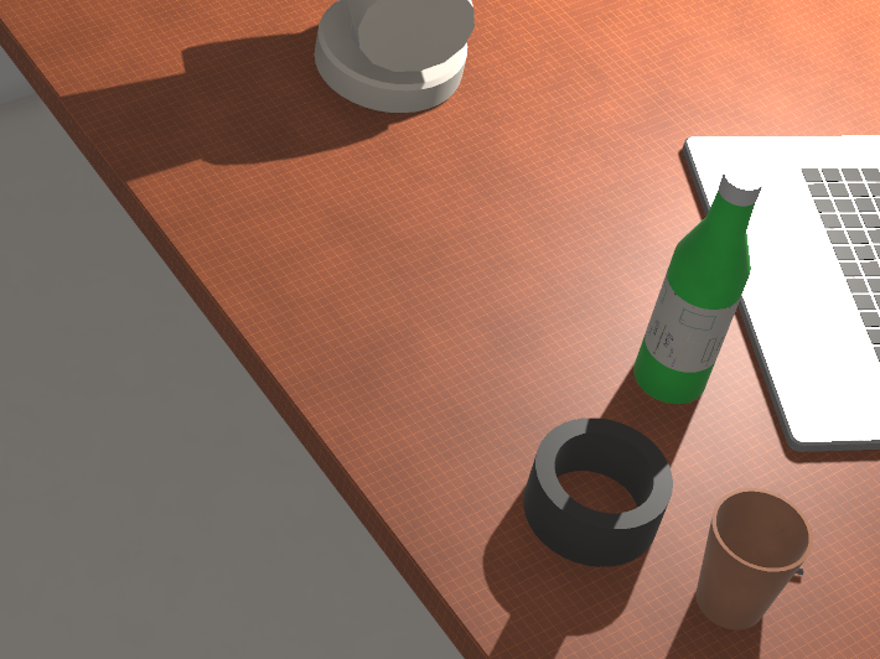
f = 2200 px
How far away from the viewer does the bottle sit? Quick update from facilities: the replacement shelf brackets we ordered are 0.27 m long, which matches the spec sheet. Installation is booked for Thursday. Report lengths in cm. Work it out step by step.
Physical size: about 5.8 cm
Endpoints: (668, 268), (740, 295)
Size in pixels = sqrt((740 - 668)^2 + (295 - 268)^2) = 77 px
Distance = focal length * physical size / size in pixels = 2200 * 5.8 / 77 = 165.7 cm
